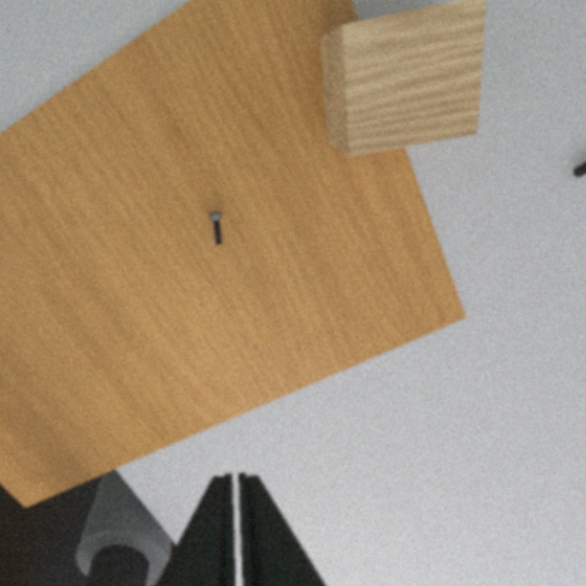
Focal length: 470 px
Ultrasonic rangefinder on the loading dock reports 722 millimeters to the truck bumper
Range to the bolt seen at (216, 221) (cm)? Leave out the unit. 31.4
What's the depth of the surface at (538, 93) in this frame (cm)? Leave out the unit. 31.6
